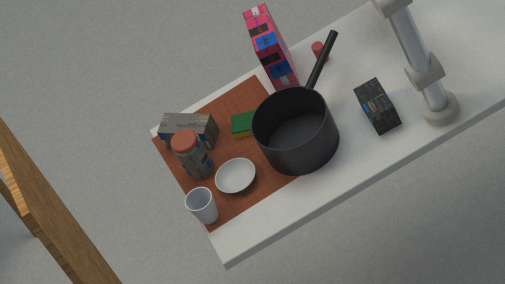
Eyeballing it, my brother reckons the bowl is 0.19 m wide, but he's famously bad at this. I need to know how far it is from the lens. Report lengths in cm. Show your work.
Real span ≈ 10.6 cm
Opposite edges: (220, 190), (249, 160)
Span in the image = √((249 − 220)² + (190 − 160)²) = 42 px
Focal length ≈ 1800 px
Depth = focal length × real span ÷ span in the image = 1800 × 10.6 ÷ 42 = 454.3 cm
